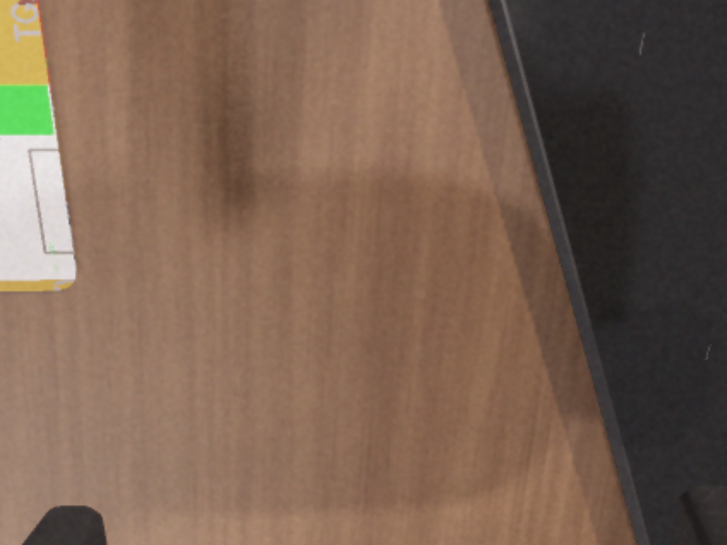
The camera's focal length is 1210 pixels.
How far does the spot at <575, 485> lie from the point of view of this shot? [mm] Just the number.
208
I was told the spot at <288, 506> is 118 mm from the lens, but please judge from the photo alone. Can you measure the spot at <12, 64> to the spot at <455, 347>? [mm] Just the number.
79
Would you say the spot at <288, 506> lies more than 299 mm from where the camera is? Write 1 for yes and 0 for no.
0
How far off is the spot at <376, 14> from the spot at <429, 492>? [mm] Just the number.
84
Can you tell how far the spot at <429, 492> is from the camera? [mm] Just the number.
208
